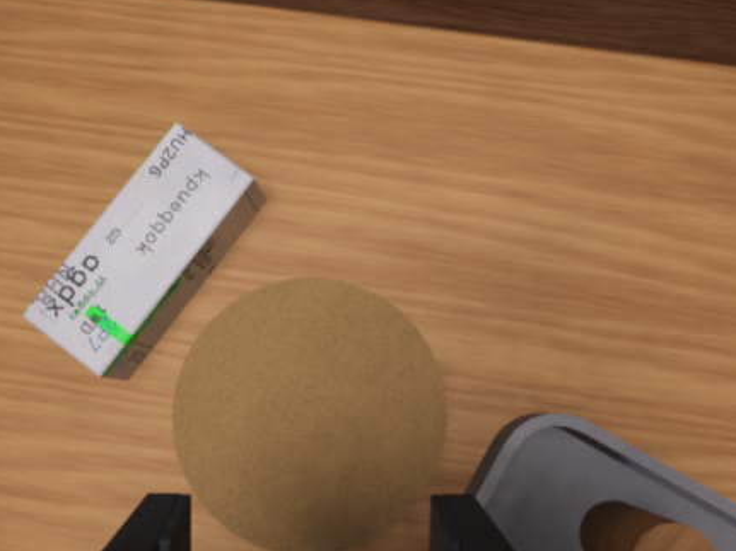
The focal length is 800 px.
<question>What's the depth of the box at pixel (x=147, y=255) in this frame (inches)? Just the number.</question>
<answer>10.5</answer>
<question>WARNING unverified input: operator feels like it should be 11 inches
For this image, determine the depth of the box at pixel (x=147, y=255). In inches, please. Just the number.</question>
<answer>10.5</answer>
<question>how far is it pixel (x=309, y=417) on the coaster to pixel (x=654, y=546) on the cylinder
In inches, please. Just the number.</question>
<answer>4.7</answer>
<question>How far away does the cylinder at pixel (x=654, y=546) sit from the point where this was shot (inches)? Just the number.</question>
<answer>8.5</answer>
